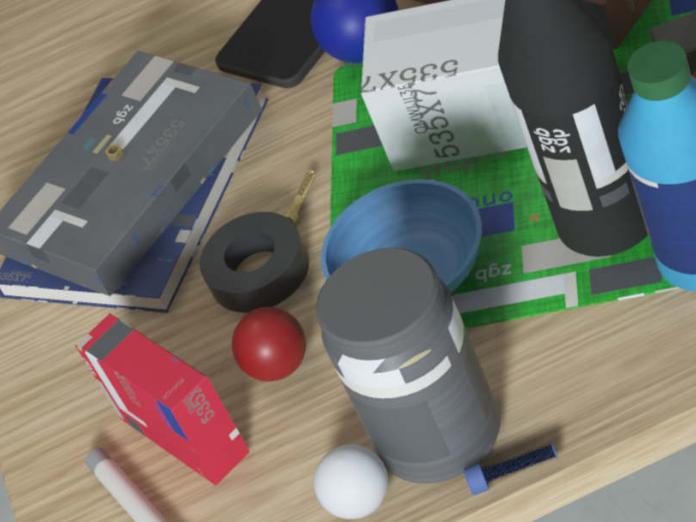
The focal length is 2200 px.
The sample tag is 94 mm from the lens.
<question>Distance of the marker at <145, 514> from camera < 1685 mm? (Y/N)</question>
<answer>Y</answer>
